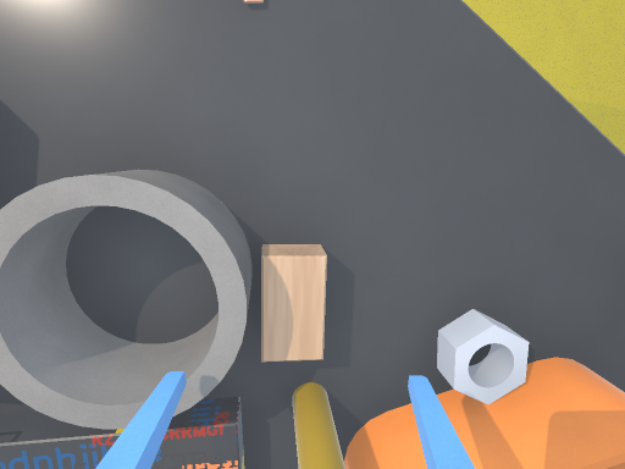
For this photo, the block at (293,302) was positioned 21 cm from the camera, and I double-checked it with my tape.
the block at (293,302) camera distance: 21 cm
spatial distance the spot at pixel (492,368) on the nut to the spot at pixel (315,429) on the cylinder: 12.7 cm
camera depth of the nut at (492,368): 25.4 cm
